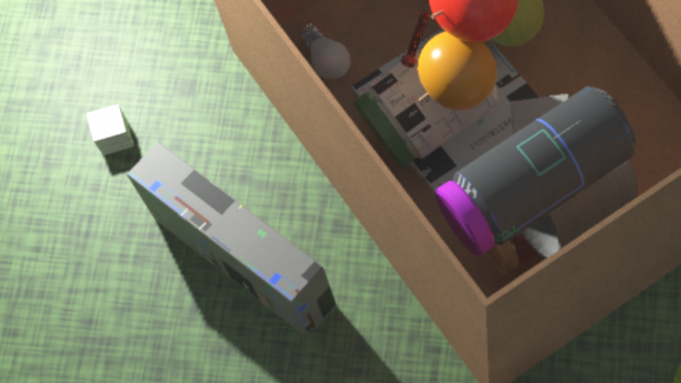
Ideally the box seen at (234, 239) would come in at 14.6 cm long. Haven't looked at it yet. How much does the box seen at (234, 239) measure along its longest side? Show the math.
Distance from the camera ≈ 107.3 cm
Endpoints: (137, 163), (328, 313)
Size in pixels = √((328 − 137)² + (313 − 163)²) = 243 px
Focal length ≈ 1320 px
Real size = distance from the camera × size in pixels / focal length = 107.3 × 243 / 1320 = 19.8 cm
